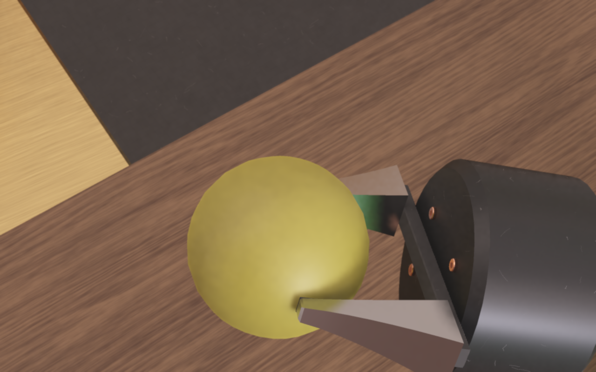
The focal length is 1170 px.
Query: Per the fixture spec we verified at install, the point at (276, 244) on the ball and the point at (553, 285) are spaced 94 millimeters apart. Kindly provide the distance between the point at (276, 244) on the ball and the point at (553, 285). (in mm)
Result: Straight line: 94 millimeters.
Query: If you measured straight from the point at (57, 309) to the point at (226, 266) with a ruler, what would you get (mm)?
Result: Straight line: 281 millimeters.
